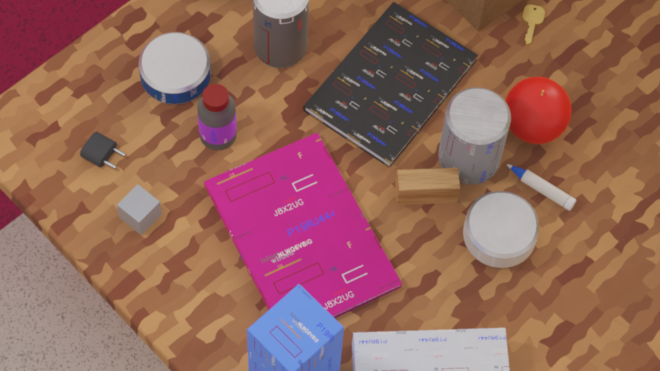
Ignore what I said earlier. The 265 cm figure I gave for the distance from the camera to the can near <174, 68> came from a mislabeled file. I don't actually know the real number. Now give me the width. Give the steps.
Distance from the camera ≈ 195.2 cm
Edge pixels: (139, 71), (209, 65)
Apparent size = sqrt((209 - 139)^2 + (71 - 65)^2) = 70 px
Focal length ≈ 1640 px
Actual size = distance from the camera * apparent size / focal length = 195.2 * 70 / 1640 = 8.3 cm
